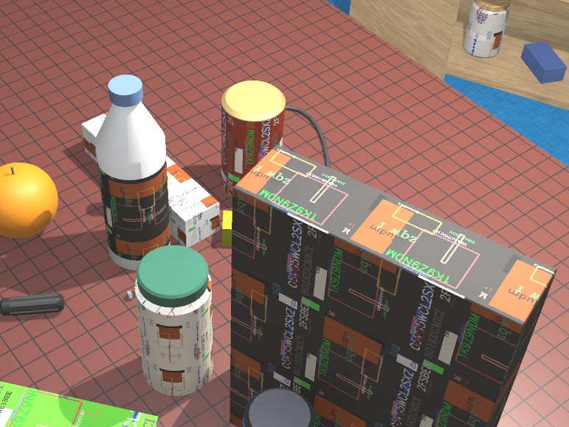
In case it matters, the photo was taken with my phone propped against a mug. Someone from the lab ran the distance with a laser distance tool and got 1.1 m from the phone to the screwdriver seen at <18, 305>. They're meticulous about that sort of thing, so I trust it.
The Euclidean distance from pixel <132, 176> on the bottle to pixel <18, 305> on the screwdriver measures 0.21 m.
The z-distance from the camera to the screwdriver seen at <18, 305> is 1.1 m.
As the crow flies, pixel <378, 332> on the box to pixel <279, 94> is 0.491 m.
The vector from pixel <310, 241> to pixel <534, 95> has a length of 2.084 m.
